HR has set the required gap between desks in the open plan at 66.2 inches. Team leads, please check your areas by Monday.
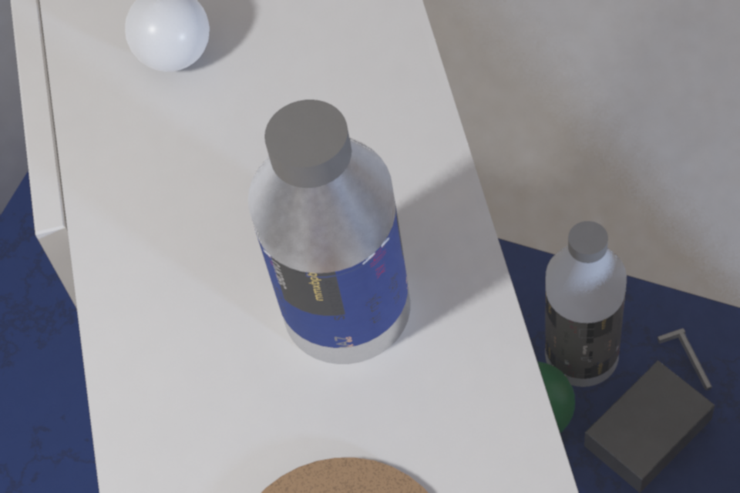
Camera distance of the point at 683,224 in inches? 88.6
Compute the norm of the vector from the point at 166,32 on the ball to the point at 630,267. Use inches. 64.3
